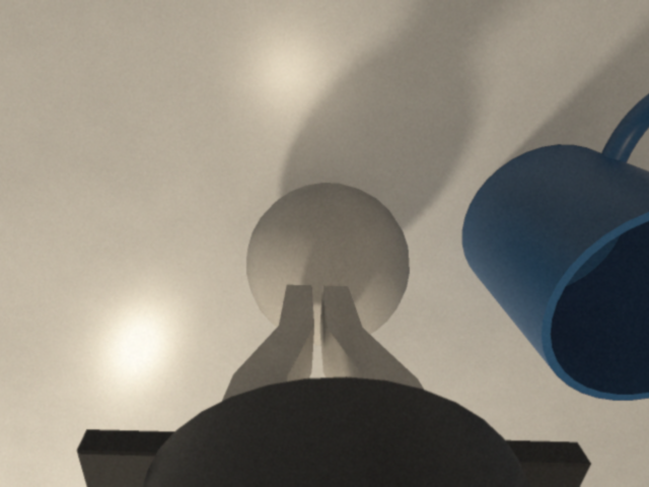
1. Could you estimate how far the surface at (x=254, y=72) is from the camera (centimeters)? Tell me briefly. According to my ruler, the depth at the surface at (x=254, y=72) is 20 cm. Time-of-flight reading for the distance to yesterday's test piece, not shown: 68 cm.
The surface at (x=254, y=72) sits 20 cm from the camera.
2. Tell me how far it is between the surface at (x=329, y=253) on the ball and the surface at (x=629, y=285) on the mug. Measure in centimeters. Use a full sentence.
Between the surface at (x=329, y=253) on the ball and the surface at (x=629, y=285) on the mug, the distance is 16 cm.
